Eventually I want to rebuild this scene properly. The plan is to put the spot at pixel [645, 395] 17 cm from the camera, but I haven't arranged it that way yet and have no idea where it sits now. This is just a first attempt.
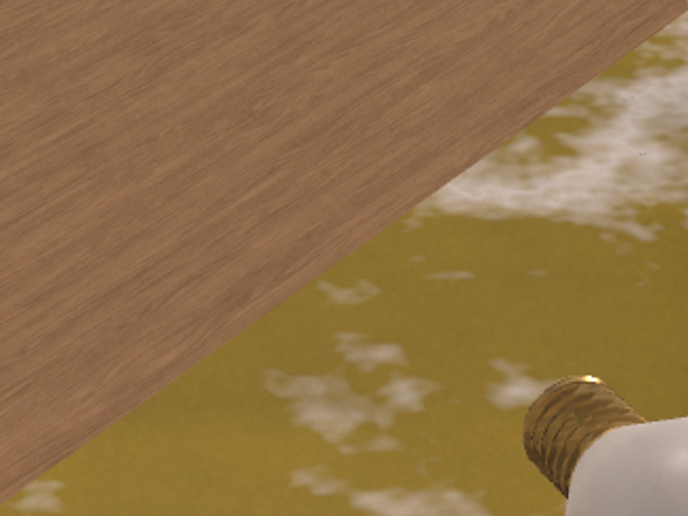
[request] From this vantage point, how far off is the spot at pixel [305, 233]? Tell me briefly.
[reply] The spot at pixel [305, 233] sits about 235.4 cm away.
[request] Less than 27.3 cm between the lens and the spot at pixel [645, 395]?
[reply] no
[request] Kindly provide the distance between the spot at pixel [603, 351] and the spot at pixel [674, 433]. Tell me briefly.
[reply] Close to 9.6 cm.
